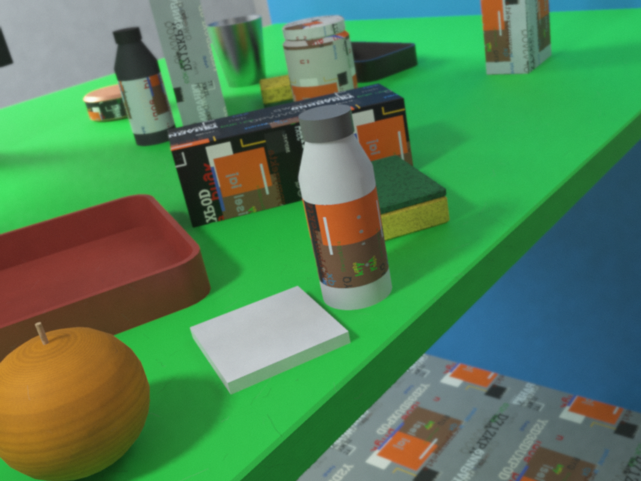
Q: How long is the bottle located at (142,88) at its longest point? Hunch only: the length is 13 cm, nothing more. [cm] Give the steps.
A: Distance ≈ 82.6 cm
Opposite edges: (125, 28), (158, 144)
Apparent size = √((158 − 125)² + (144 − 28)²) = 121 px
Focal length ≈ 730 px
Physical size = distance × apparent size ÷ focal length = 82.6 × 121 ÷ 730 = 13.7 cm
